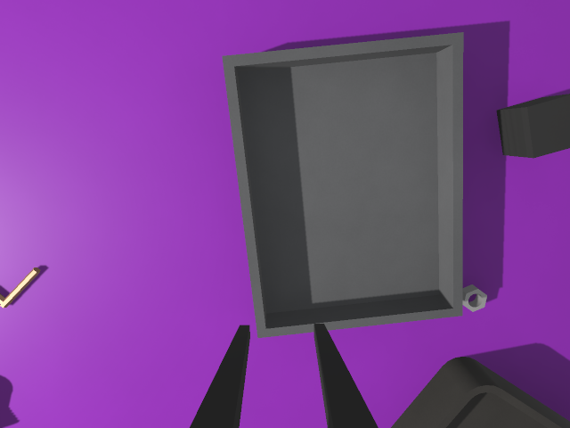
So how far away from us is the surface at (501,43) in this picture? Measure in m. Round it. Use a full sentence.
The camera sees the surface at (501,43) at a depth of 0.2 m.

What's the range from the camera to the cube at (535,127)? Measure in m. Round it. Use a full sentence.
The scene depth at the cube at (535,127) is 0.18 m.

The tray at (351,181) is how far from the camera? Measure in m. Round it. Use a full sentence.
The camera is separated from the tray at (351,181) by 0.21 m.

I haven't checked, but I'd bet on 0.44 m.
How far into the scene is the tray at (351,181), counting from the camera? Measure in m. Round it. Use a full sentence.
The camera is separated from the tray at (351,181) by 0.21 m.

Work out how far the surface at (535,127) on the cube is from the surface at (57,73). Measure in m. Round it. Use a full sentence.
A string stretched from the surface at (535,127) on the cube to the surface at (57,73) would measure 0.24 m.

